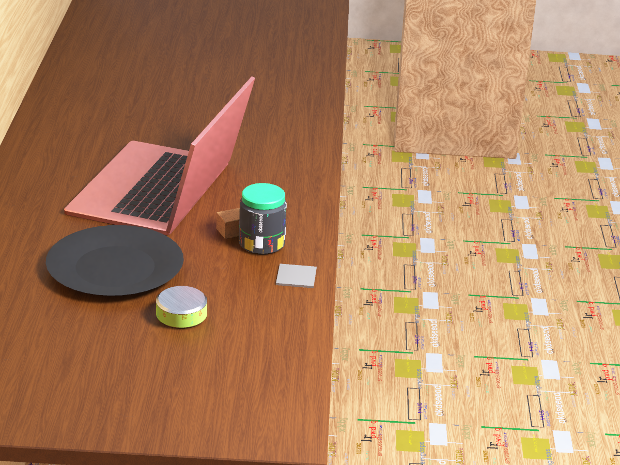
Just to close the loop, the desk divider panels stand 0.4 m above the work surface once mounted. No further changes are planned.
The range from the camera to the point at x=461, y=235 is 4.5 m.
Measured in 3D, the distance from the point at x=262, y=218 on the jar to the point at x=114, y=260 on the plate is 0.3 m.
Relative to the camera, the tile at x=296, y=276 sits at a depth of 2.6 m.
